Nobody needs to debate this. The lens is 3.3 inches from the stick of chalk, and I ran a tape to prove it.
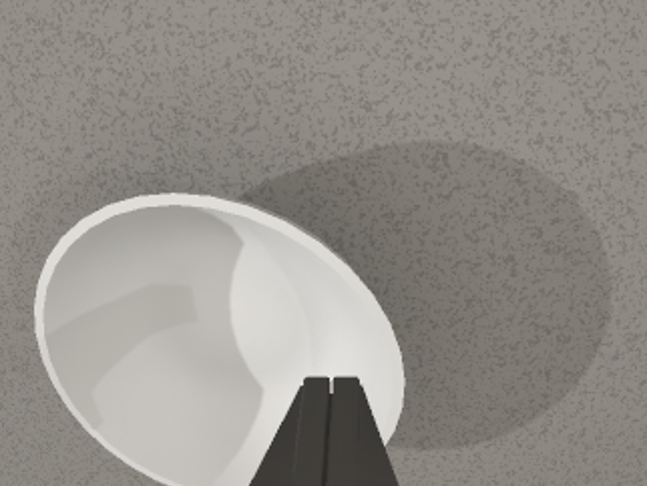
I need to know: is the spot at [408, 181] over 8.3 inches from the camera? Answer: no
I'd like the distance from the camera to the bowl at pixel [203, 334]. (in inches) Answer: 8 inches
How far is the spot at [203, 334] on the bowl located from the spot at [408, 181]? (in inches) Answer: 3.2 inches
